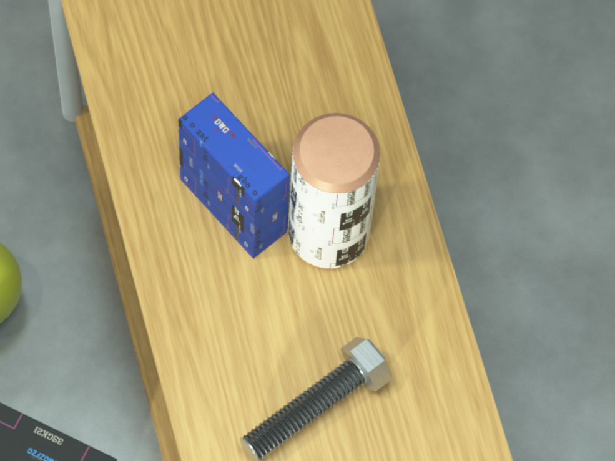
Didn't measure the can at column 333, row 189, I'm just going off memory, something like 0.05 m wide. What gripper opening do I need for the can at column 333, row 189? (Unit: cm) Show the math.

Distance ≈ 169.2 cm
Edge pixels: (290, 185), (375, 196)
Apparent size = √((375 - 290)² + (196 - 185)²) = 86 px
Focal length ≈ 2760 px
True size = distance · apparent size / focal length = 169.2 · 86 / 2760 = 5.3 cm
